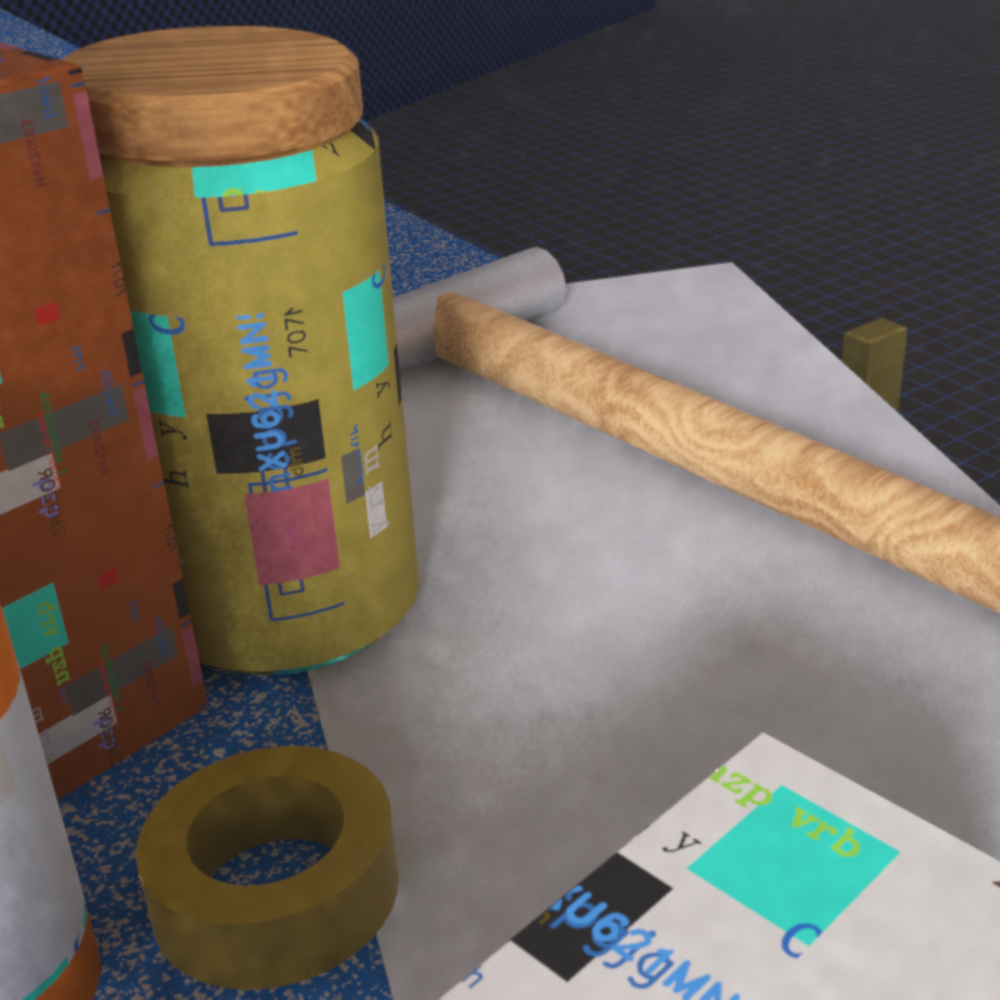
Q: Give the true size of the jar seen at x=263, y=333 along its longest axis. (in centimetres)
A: 15.8 centimetres
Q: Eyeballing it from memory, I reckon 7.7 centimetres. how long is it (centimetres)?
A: 15.8 centimetres
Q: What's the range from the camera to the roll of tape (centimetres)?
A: 27.6 centimetres
